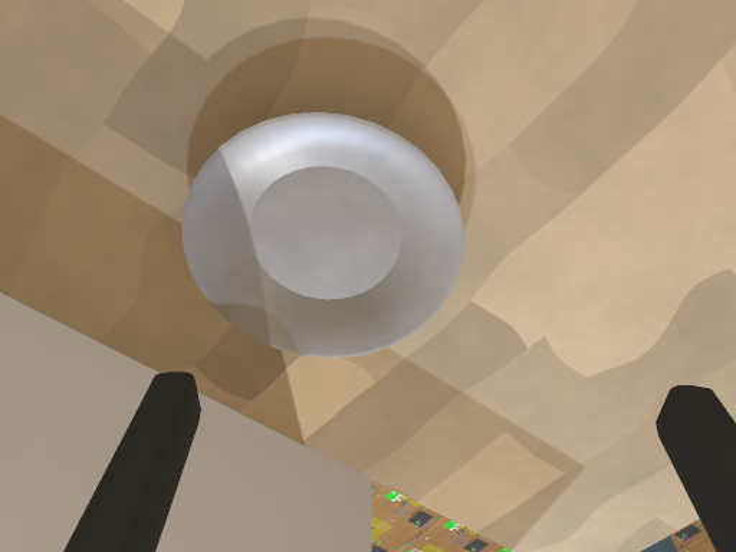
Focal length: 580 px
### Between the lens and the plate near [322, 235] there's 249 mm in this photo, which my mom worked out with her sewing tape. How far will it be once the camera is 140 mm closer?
109 mm

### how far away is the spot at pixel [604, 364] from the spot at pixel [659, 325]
roughly 32 mm

